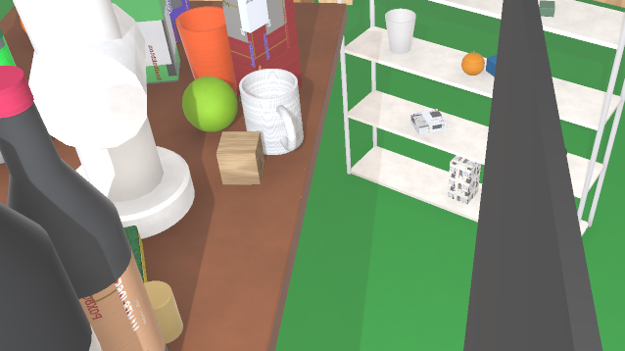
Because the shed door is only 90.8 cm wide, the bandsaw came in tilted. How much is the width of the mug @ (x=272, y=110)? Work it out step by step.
Depth ≈ 83.3 cm
Edge pixels: (244, 115), (300, 107)
Size in pixels = sqrt((300 - 244)^2 + (115 - 107)^2) = 57 px
Focal length ≈ 720 px
True size = depth * size in pixels / focal length = 83.3 * 57 / 720 = 6.6 cm
